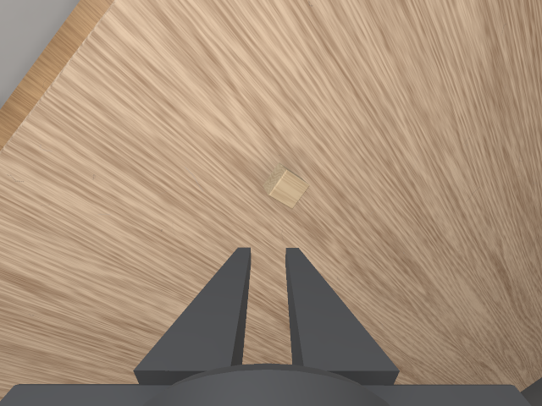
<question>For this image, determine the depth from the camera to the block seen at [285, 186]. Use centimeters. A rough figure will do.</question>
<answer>20</answer>
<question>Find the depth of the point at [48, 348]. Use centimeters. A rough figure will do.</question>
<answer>24</answer>
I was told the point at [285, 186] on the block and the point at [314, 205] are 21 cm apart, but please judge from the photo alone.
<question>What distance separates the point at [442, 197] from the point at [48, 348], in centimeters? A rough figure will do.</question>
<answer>49</answer>
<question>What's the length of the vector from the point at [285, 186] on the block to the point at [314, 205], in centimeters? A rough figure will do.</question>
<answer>6</answer>
